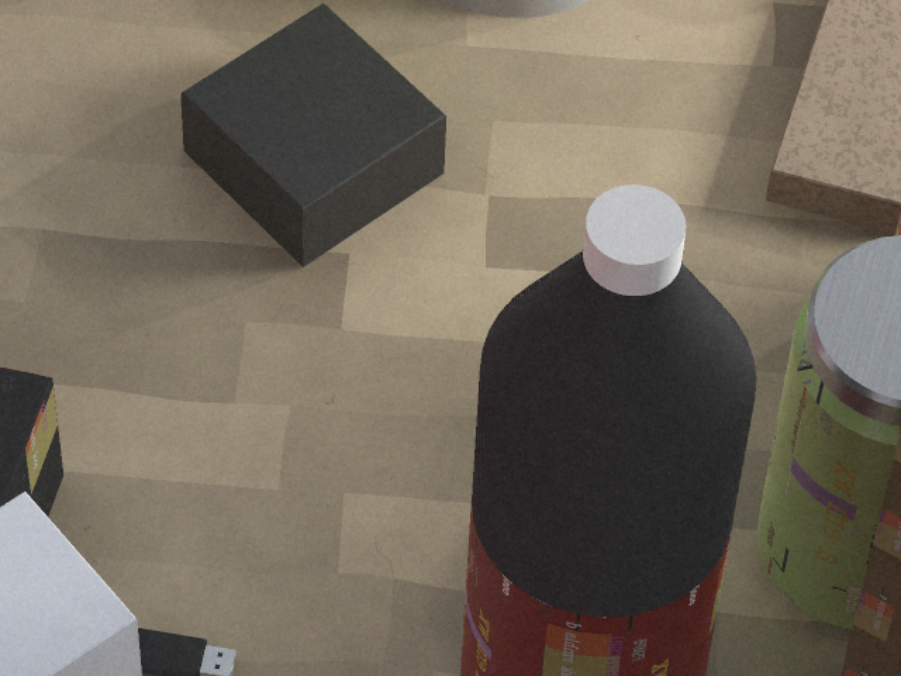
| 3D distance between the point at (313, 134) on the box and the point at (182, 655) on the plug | 23.1 centimeters |
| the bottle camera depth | 107.3 centimeters |
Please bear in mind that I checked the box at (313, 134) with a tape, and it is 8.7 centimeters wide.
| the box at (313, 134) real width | 8.7 centimeters |
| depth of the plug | 131.4 centimeters |
